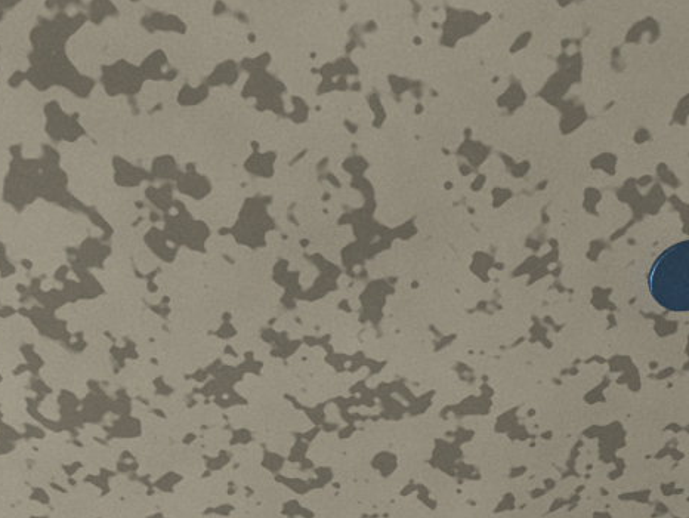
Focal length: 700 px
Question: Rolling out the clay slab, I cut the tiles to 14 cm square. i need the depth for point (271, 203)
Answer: 16.9 cm

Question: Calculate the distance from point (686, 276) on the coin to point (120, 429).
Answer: 15.5 cm

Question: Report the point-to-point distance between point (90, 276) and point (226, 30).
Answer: 6.8 cm

